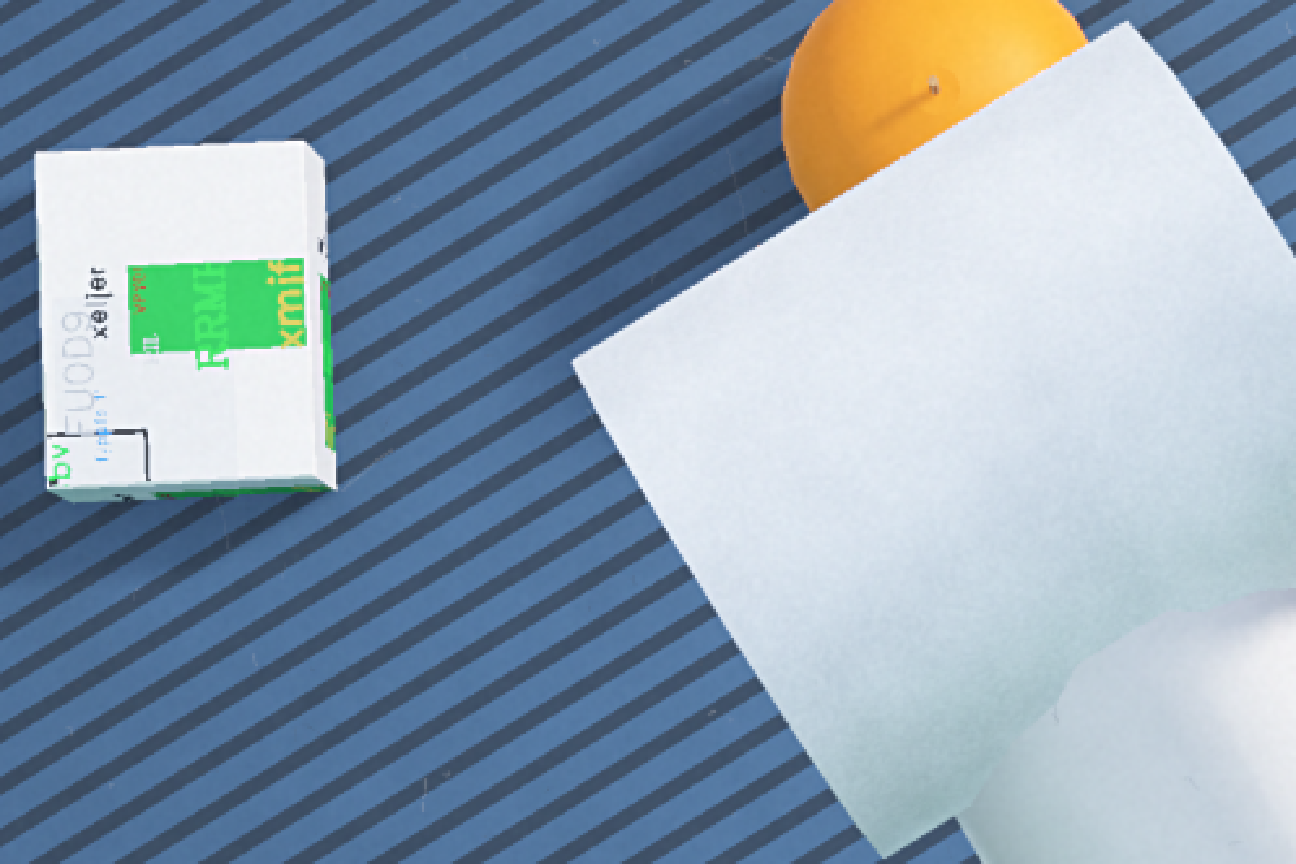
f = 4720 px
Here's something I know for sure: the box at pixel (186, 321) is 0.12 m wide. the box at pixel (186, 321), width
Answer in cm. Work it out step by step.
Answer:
True size ≈ 12.0 cm, as given
No estimate is needed, so the answer is 12.0 cm.
